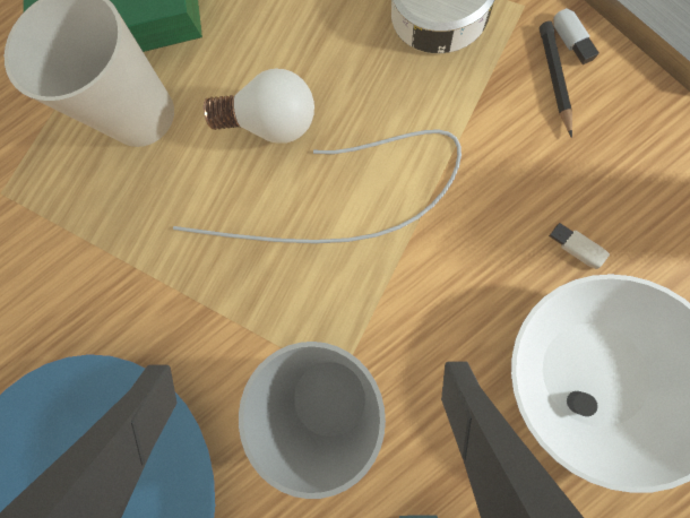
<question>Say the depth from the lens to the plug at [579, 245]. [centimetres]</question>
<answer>30.1 cm</answer>
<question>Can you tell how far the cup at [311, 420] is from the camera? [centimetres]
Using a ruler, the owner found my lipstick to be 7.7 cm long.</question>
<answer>30.1 cm</answer>
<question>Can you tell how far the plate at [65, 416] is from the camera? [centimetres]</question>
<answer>32.1 cm</answer>
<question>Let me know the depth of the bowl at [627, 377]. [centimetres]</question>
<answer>28.5 cm</answer>
